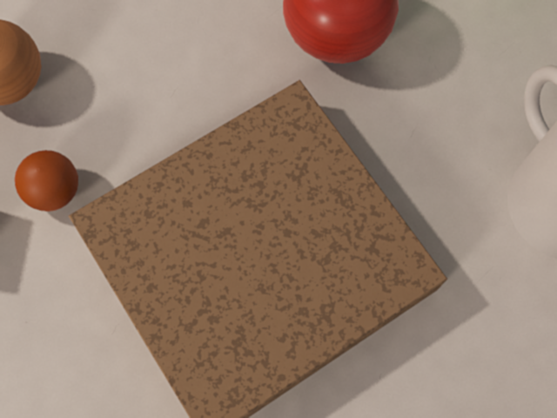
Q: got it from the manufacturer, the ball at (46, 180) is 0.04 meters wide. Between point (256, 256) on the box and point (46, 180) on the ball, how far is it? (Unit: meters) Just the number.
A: 0.15
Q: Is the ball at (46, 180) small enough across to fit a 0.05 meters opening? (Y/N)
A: Y
